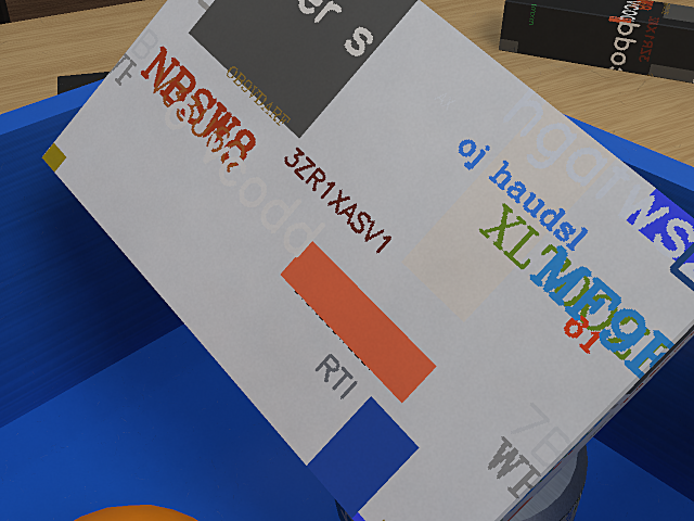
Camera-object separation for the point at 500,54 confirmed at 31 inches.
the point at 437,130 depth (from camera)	10.4 inches
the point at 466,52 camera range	10.4 inches
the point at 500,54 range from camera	31 inches
